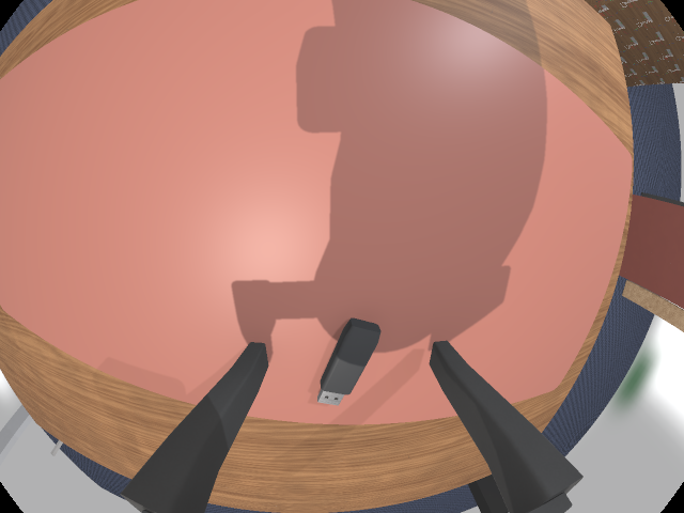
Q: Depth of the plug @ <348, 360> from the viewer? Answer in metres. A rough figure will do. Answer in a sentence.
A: In camera coordinates, the plug @ <348, 360> has a depth of 0.11 m.
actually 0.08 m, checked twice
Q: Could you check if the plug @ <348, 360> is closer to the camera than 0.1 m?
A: Yep.
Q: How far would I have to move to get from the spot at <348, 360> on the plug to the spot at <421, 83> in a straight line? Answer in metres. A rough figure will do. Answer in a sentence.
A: A string stretched from the spot at <348, 360> on the plug to the spot at <421, 83> would measure 0.09 m.
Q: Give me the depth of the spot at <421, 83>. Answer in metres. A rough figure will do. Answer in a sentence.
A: The camera is separated from the spot at <421, 83> by 0.06 m.
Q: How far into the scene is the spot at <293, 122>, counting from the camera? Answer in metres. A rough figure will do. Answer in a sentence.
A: Seen from the camera, the spot at <293, 122> lies at a depth of 0.06 m.
